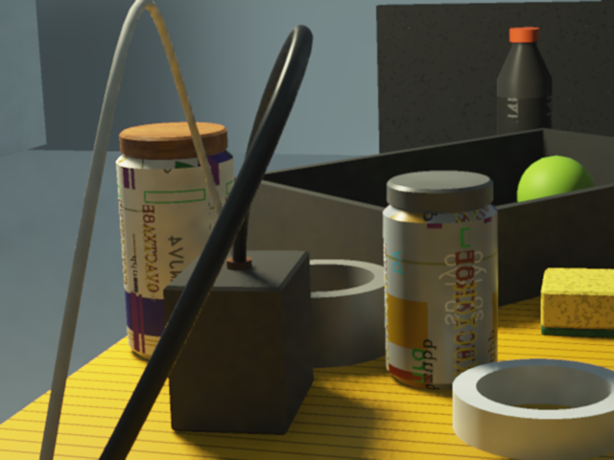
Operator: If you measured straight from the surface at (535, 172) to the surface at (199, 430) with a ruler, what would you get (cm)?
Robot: The distance is about 53.3 centimeters.
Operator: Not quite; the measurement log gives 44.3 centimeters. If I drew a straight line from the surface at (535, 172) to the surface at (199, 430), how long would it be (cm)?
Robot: It comes to 44.3 centimeters.
